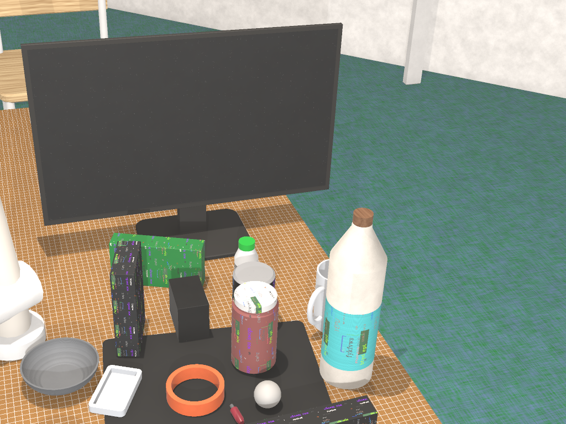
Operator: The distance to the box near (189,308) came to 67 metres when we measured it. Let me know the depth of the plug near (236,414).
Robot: Around 1.24 metres.
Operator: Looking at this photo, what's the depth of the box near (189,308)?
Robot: 67 metres can't be right. It looks like about 1.37 metres.
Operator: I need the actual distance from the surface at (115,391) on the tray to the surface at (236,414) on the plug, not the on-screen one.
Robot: roughly 0.2 metres
